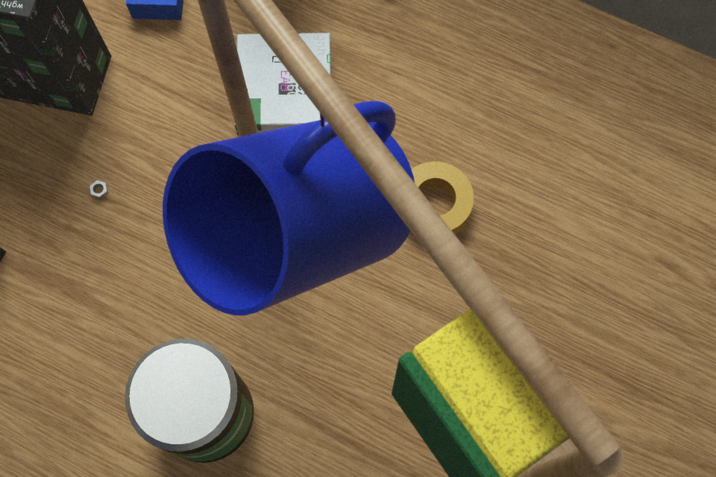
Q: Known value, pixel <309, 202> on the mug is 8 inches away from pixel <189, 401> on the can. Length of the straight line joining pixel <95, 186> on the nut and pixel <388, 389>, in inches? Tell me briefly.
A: I get 9.7 inches.
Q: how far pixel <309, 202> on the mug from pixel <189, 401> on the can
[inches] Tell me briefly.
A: It comes to 8 inches.
